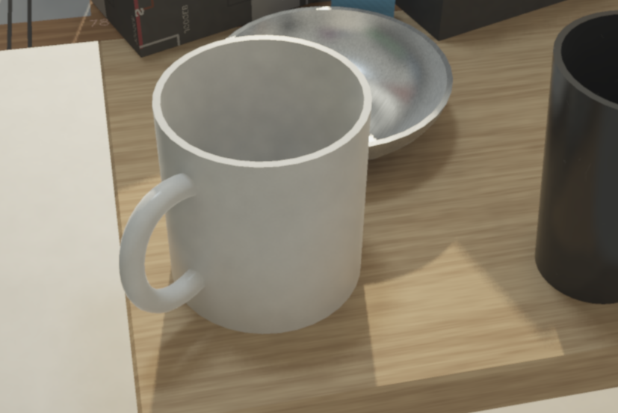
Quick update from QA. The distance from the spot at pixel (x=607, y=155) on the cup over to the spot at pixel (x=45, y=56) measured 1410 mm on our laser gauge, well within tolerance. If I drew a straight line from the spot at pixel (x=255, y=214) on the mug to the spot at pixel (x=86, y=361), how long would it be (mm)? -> 870
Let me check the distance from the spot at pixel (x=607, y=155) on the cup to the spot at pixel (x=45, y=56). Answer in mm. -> 1410
